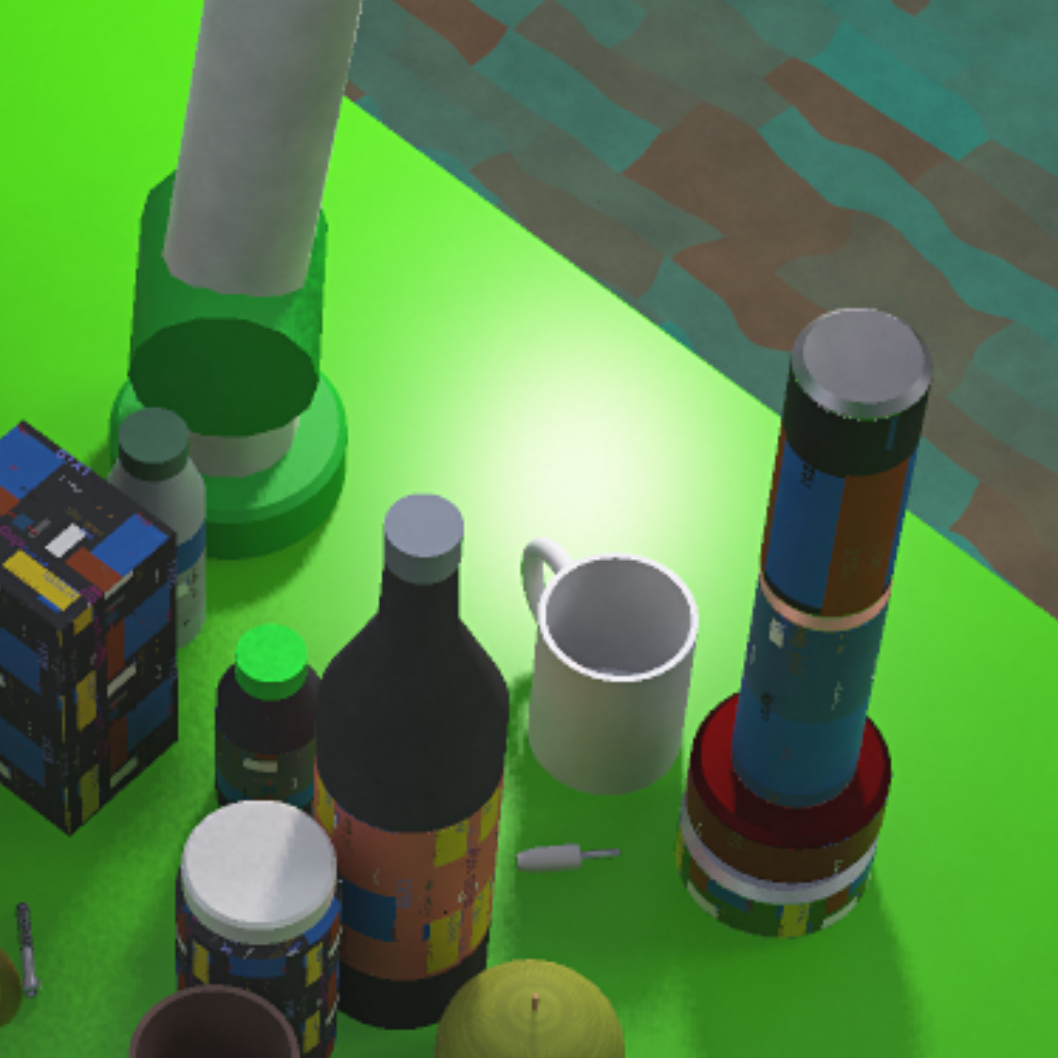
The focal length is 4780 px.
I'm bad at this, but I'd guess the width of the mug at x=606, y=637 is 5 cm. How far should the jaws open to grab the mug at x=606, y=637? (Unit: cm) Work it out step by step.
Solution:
Depth ≈ 202.0 cm
Opposite edges: (536, 666), (691, 666)
Span in the image = 691 - 536 = 155 px
Real span = depth * span in the image / focal length = 202.0 * 155 / 4780 = 6.6 cm
